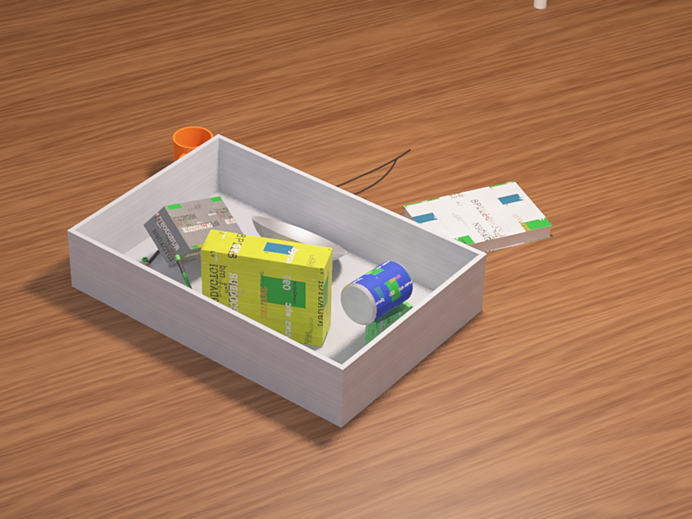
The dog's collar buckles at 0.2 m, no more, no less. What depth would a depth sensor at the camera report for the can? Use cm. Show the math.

Actual size ≈ 12.6 cm
Opposite edges: (344, 312), (408, 273)
Apparent size = √((408 - 344)² + (312 - 273)²) = 75 px
Focal length ≈ 1920 px
Distance = focal length × actual size / apparent size = 1920 × 12.6 / 75 = 322.6 cm
